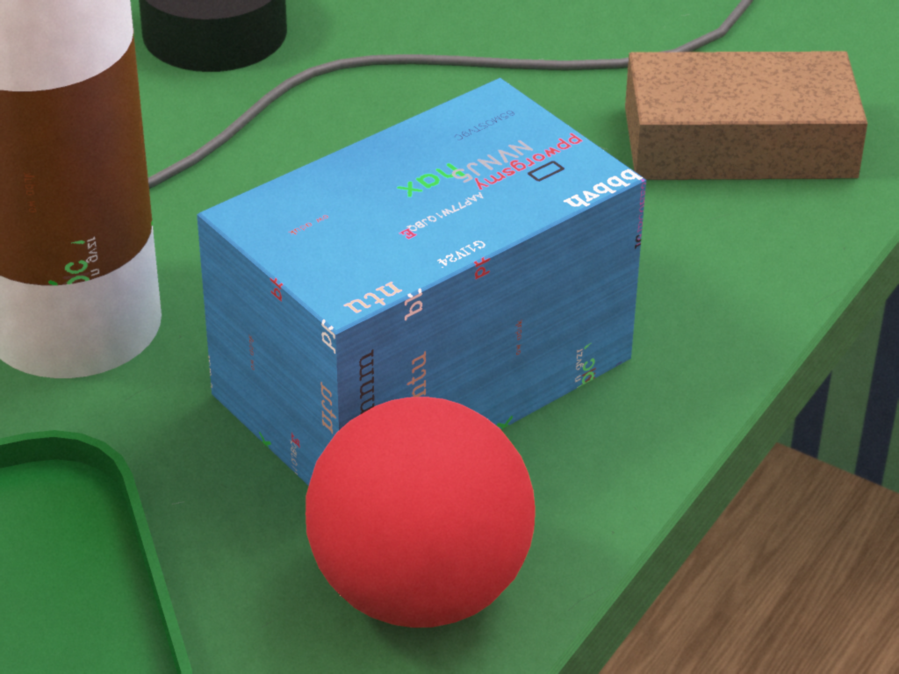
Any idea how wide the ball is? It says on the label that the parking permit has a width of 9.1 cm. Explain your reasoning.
Distance from the camera ≈ 62.5 cm
Endpoints: (305, 512), (535, 512)
Apparent size = 535 - 305 = 230 px
Focal length ≈ 2190 px
Actual size = distance from the camera · apparent size / focal length = 62.5 · 230 / 2190 = 6.6 cm
